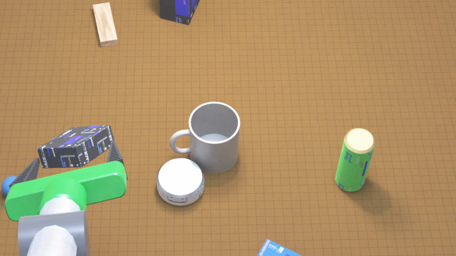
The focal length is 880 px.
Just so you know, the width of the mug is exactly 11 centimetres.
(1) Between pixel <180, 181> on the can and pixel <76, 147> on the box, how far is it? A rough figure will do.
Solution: 44 centimetres
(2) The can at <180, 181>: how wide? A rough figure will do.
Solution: 9 centimetres
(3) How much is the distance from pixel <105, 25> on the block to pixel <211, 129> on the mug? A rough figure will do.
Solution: 35 centimetres
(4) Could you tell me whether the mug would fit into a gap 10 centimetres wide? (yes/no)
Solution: No
